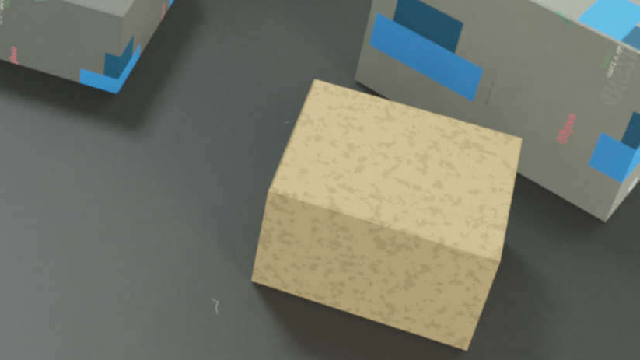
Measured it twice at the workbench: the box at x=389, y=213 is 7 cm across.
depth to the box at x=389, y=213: 37.1 cm
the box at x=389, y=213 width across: 7 cm
